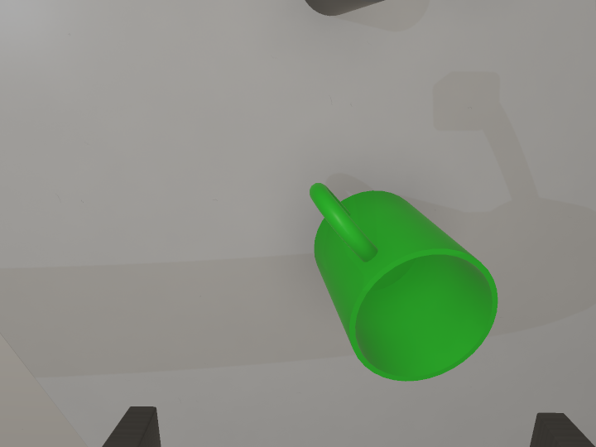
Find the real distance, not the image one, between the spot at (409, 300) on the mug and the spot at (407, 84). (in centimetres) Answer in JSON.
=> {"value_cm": 13.8}
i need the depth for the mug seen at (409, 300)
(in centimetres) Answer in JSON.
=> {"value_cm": 28.4}
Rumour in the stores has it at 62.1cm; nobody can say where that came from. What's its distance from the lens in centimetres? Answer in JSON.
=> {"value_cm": 28.4}
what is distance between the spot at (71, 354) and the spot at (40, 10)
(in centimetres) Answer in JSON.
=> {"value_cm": 21.3}
